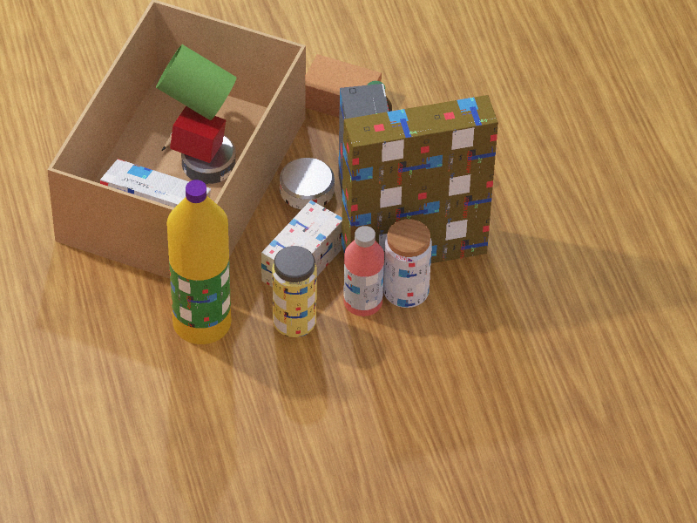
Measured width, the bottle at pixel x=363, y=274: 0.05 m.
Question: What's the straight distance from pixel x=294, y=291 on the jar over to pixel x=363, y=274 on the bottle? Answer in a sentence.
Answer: The vector from pixel x=294, y=291 on the jar to pixel x=363, y=274 on the bottle has a length of 0.1 m.

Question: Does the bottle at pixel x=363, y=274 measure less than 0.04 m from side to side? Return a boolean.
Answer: False

